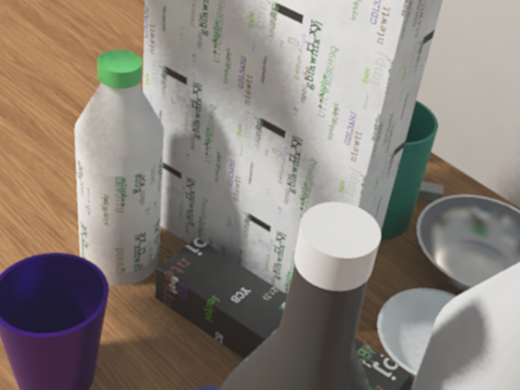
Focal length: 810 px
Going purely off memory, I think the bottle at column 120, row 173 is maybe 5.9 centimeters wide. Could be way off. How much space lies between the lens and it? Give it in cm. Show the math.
Real size ≈ 6.1 cm
Edge pixels: (76, 167), (162, 167)
Apparent size = 162 − 76 = 86 px
Depth = focal length × real size ÷ apparent size = 810 × 6.1 ÷ 86 = 57.5 cm
